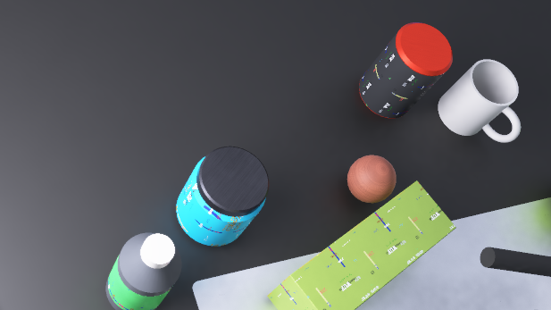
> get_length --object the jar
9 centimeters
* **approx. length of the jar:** 9 centimeters
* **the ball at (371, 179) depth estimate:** 74.4 centimeters
